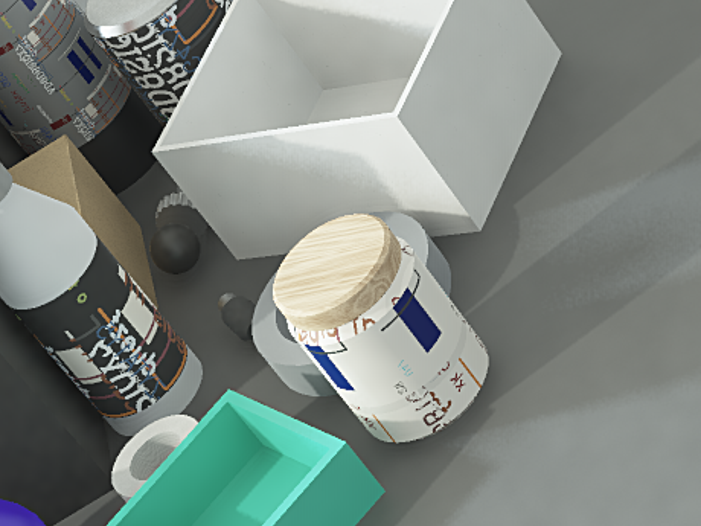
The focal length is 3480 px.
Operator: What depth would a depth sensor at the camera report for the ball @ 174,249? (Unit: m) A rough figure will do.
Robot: 1.9 m.
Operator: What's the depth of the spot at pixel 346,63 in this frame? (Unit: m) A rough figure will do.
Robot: 1.9 m.
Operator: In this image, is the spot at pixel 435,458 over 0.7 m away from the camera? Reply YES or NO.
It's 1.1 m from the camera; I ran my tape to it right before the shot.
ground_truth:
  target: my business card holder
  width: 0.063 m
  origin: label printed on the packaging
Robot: YES.
